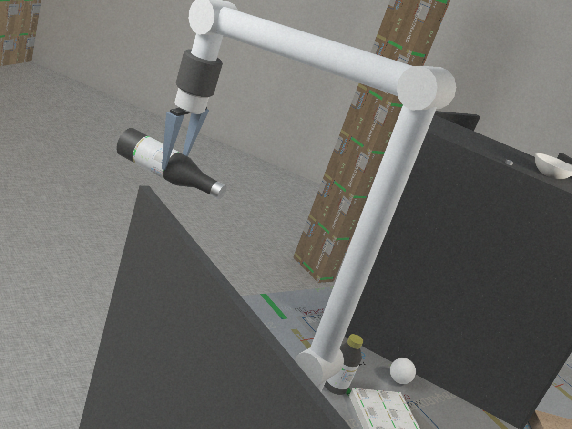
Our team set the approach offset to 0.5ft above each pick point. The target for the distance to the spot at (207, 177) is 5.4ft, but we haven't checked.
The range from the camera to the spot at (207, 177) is 4ft.
